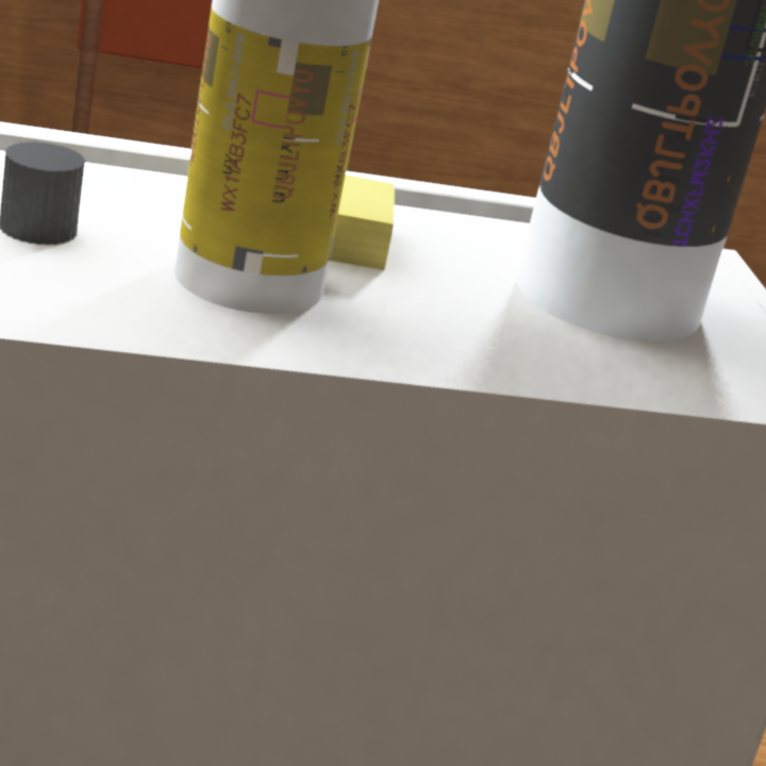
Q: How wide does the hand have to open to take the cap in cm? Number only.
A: 2.8
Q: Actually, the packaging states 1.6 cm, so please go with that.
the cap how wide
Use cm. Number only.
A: 1.6
